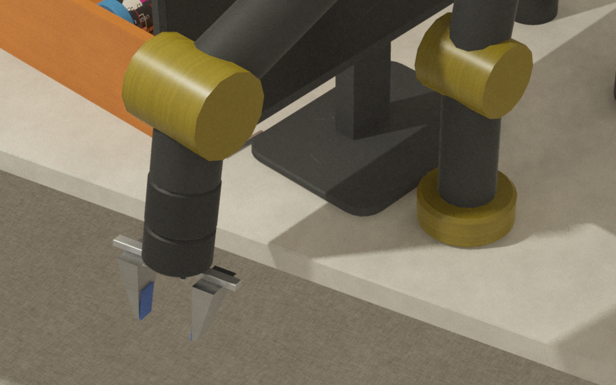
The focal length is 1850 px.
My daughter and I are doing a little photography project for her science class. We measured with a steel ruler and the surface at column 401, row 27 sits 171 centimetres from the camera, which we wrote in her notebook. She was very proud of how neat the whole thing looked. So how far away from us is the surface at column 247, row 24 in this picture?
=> It's 130 centimetres away.
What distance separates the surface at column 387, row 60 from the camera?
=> The depth is 173 centimetres.
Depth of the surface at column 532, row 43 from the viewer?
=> 189 centimetres from the camera.
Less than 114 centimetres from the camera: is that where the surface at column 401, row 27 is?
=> no
